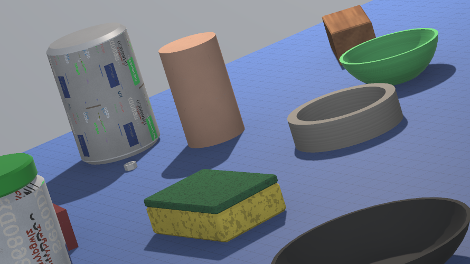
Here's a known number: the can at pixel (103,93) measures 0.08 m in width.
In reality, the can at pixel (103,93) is 0.08 m wide.
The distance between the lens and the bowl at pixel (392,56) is 1.92 m.
